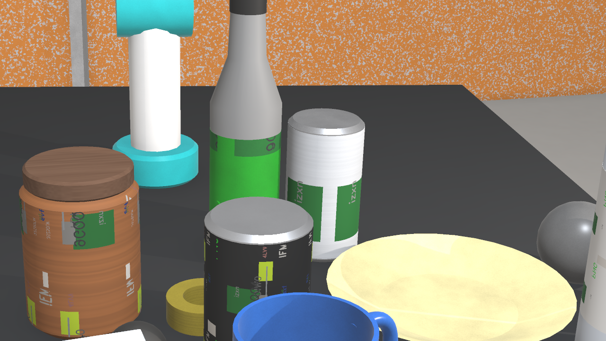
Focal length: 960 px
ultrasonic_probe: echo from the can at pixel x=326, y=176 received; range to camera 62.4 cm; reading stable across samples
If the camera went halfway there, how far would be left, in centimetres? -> 31.2 cm.
